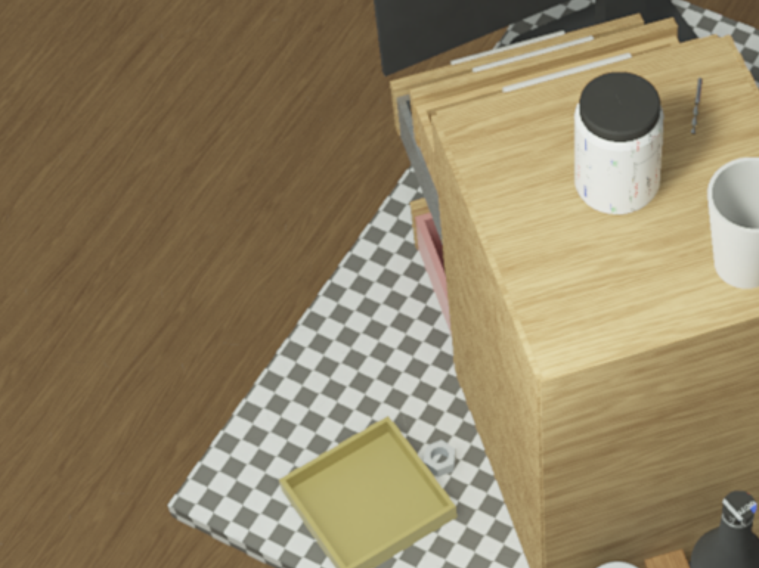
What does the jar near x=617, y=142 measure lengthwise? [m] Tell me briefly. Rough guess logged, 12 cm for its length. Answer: It's about 0.13 m long.
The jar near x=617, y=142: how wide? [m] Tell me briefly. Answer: It's about 0.07 m across.
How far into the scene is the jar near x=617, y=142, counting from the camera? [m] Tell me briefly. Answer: Somewhere near 1.72 m.
